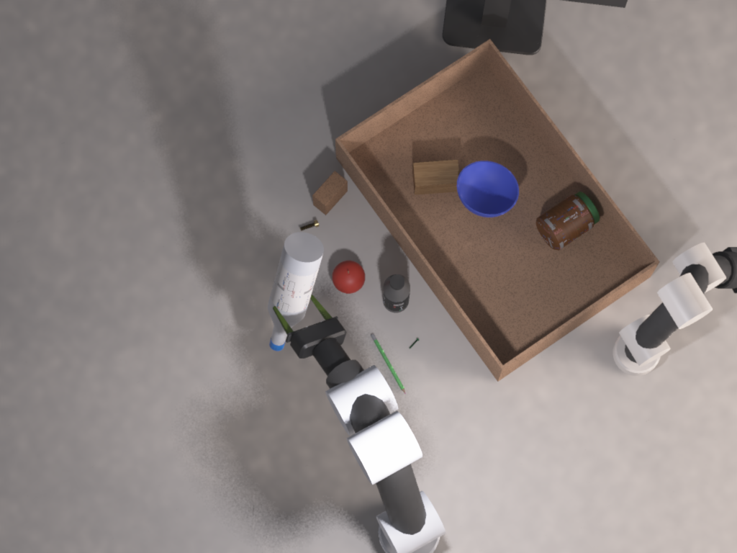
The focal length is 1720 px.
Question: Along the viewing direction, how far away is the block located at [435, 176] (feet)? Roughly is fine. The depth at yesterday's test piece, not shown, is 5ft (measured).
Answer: 12ft

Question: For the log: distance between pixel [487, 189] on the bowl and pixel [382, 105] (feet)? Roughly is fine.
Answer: 1ft

